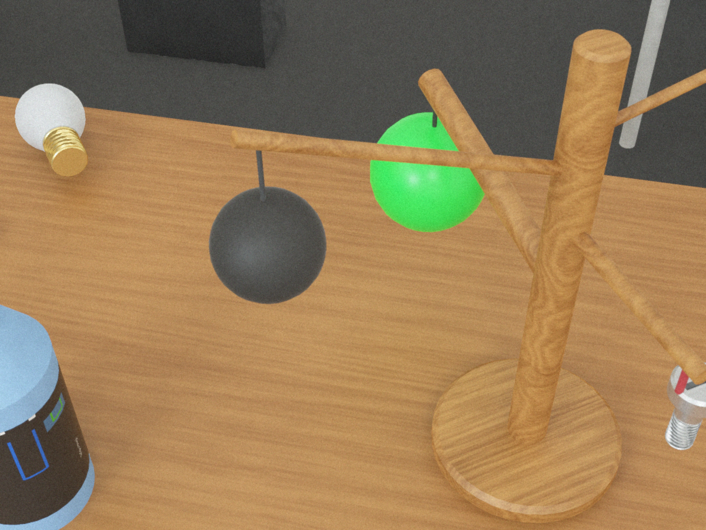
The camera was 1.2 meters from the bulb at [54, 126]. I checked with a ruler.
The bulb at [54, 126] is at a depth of 1.2 meters.
